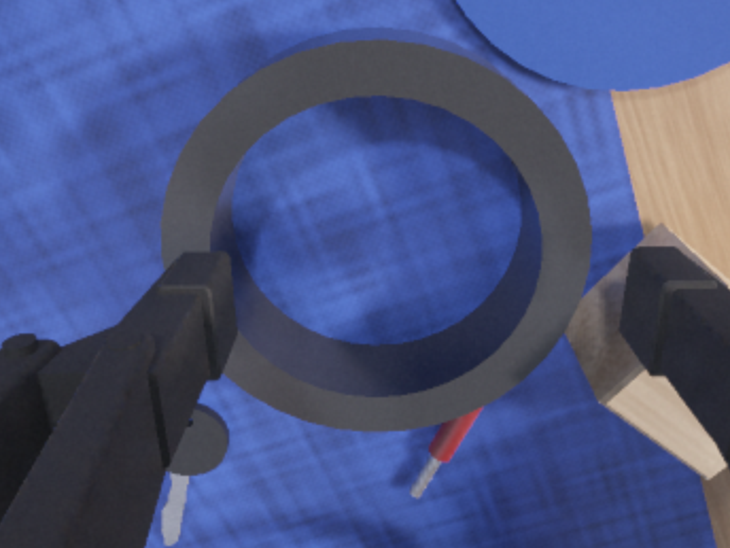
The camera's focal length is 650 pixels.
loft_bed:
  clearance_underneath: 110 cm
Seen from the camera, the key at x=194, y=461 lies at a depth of 20.4 cm.
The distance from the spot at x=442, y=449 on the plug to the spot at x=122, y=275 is 10.4 cm.
